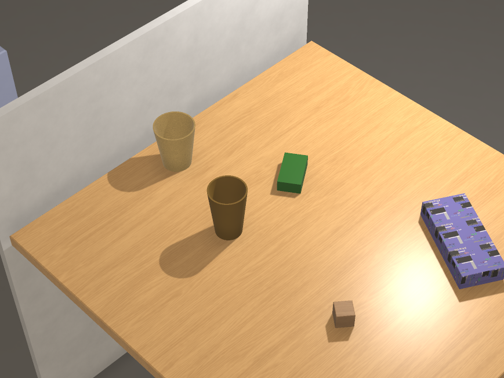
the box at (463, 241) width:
0.09 meters.
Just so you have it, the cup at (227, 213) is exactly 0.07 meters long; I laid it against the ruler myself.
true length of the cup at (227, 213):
0.07 meters.
